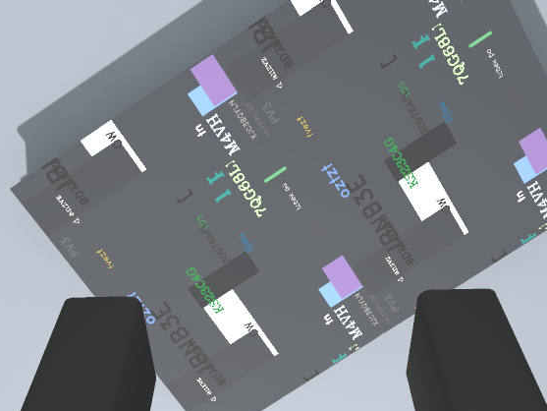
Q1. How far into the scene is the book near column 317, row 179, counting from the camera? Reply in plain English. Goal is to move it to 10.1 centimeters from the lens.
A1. It's about 22.2 centimeters away.

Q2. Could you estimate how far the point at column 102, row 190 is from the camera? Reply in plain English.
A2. That's 21.6 centimeters.

